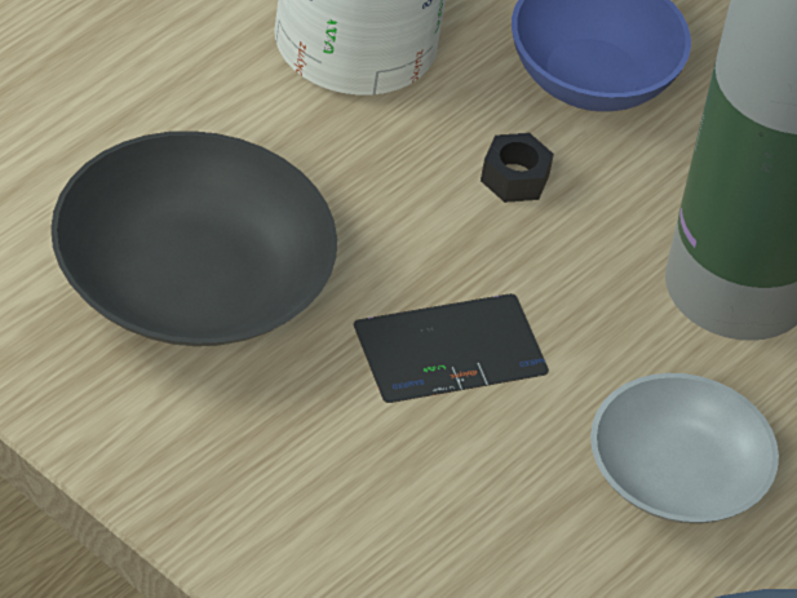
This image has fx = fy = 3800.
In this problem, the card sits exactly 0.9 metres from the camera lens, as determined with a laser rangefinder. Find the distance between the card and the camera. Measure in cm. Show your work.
Distance from the camera = 90.0 cm (your figure)
So the depth is 90.0 cm.
